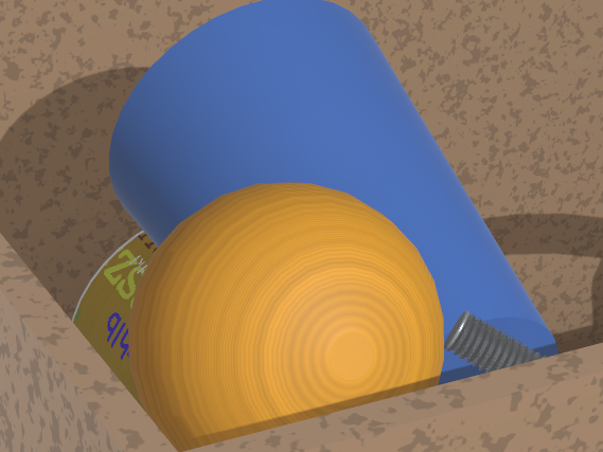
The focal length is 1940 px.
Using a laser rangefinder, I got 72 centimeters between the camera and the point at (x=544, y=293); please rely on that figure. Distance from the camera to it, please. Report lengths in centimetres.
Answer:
72 centimeters.
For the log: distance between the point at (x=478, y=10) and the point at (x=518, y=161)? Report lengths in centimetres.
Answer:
Approximately 6.5 centimeters.
